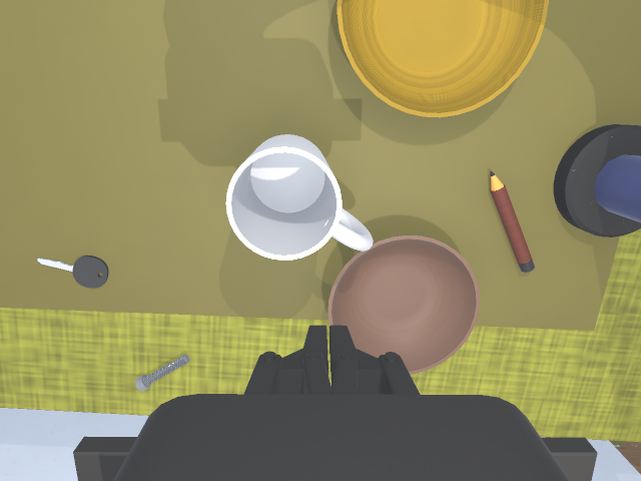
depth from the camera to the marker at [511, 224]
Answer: roughly 14.3 inches
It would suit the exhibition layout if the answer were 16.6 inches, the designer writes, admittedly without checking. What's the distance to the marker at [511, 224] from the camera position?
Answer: roughly 14.3 inches
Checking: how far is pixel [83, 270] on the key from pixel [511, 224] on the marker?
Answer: roughly 14 inches
